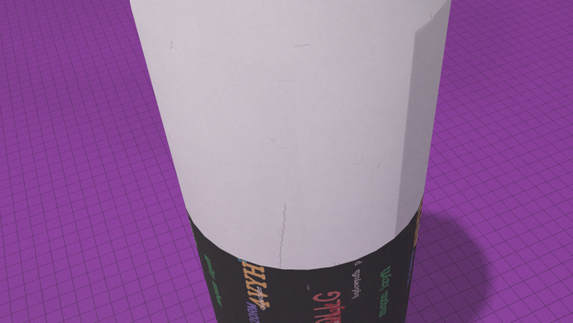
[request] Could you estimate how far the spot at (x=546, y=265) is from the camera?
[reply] about 36.3cm
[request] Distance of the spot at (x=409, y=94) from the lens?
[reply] about 15.1cm
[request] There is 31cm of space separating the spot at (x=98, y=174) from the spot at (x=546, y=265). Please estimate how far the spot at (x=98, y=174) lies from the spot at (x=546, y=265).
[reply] 31cm
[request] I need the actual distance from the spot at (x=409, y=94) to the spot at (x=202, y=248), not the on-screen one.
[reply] about 9.4cm
